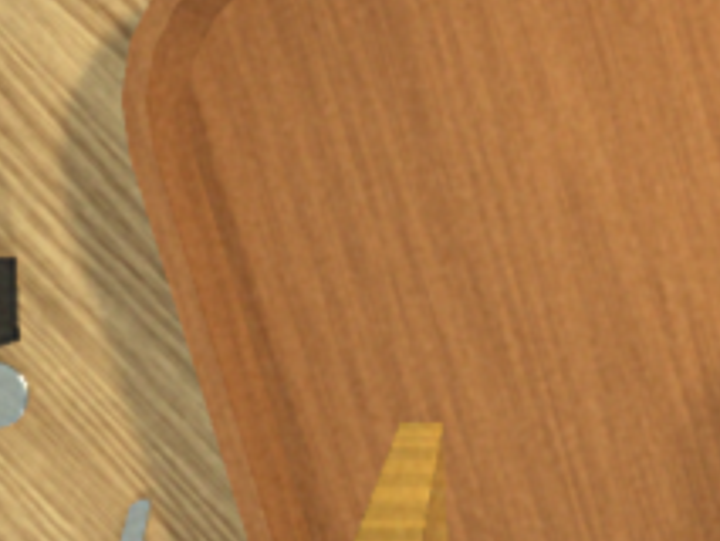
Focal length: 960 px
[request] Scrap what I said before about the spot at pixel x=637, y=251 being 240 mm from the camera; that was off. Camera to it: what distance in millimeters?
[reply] around 265 mm
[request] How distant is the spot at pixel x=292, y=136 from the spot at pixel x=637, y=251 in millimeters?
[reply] around 105 mm
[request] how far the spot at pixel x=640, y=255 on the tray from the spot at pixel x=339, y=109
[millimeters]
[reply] around 96 mm
